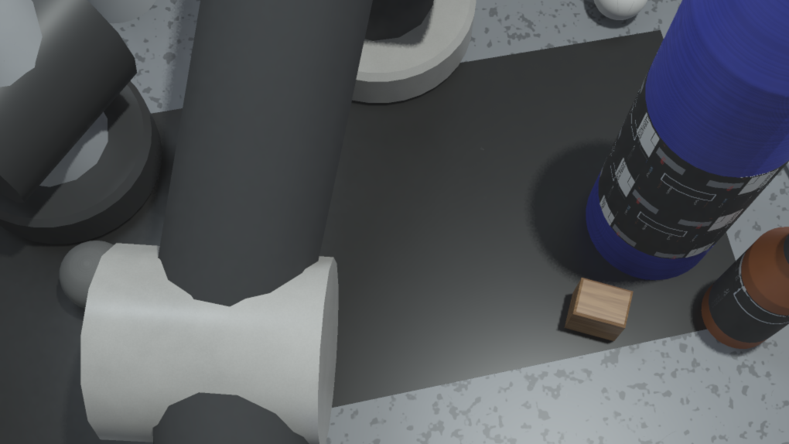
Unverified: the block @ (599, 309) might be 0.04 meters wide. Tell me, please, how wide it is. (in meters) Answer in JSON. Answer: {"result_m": 0.036}
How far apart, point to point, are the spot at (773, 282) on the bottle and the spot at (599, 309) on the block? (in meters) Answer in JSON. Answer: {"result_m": 0.106}
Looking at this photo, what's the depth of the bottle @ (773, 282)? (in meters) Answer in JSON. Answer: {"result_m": 0.52}
